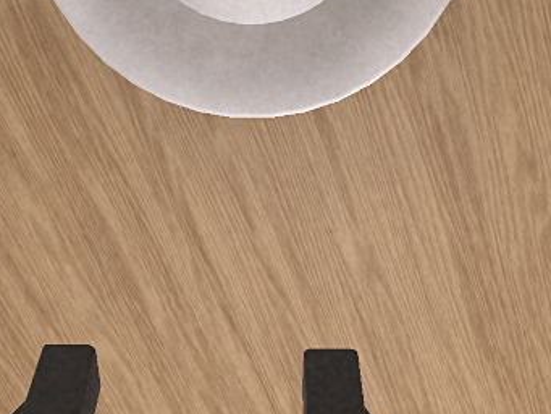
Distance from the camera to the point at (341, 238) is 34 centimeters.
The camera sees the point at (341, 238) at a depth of 34 centimeters.
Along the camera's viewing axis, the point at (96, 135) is 31.9 centimeters out.
